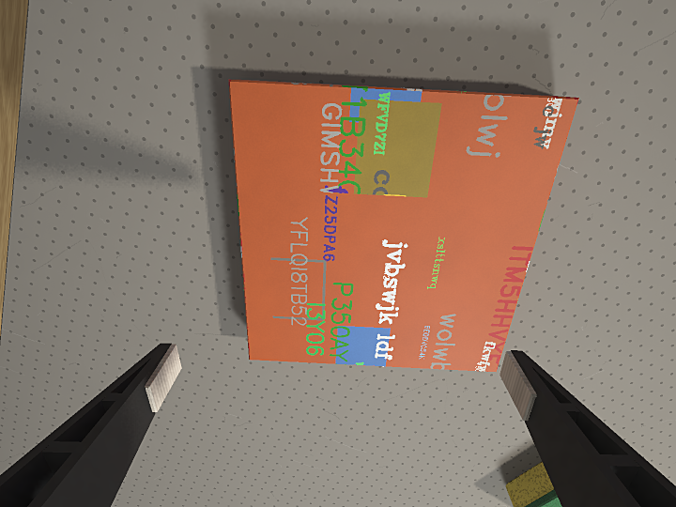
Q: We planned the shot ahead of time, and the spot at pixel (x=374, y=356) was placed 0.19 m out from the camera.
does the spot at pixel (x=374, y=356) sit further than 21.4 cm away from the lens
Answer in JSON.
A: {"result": false}
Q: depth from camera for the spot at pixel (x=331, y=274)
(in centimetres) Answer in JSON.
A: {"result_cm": 17}
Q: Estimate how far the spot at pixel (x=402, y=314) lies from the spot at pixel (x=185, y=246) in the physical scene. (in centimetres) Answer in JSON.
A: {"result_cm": 11.4}
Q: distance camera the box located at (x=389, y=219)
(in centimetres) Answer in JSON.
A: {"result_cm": 15.8}
